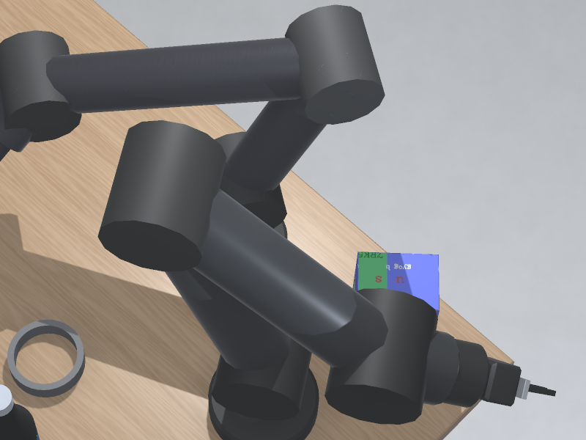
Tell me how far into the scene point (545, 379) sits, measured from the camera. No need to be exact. 2.8 m.
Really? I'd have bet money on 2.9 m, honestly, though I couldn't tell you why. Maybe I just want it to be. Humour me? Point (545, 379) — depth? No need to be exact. 2.8 m.
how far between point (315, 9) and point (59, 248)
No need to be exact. 0.5 m.
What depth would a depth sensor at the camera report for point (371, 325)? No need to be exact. 1.7 m.
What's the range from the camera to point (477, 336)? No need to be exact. 2.1 m.
